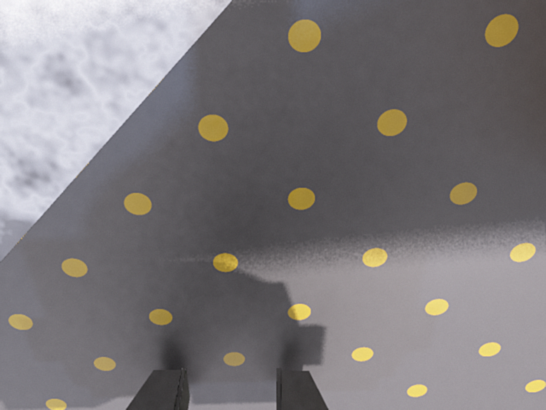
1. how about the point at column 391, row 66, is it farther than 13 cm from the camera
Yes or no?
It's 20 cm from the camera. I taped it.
yes
